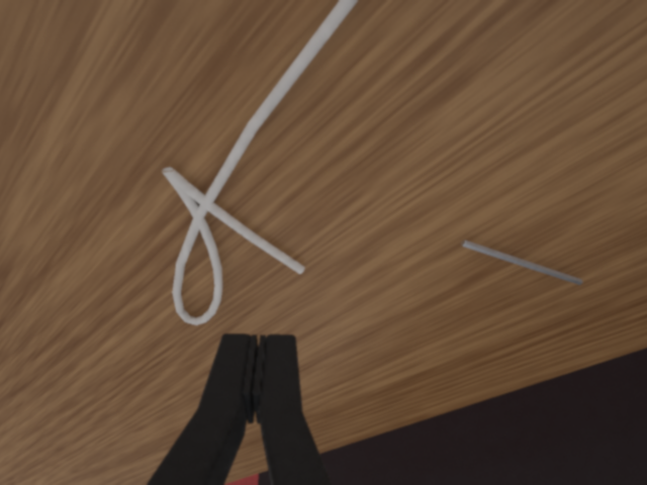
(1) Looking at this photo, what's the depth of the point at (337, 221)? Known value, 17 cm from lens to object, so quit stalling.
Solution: 17 cm
